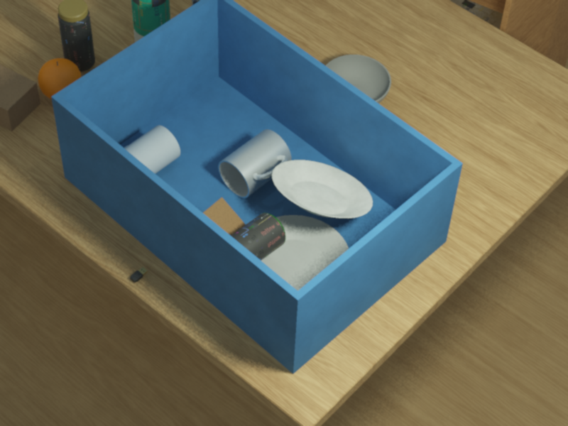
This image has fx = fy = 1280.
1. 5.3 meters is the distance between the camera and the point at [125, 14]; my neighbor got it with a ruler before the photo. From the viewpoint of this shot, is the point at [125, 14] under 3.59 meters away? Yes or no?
no
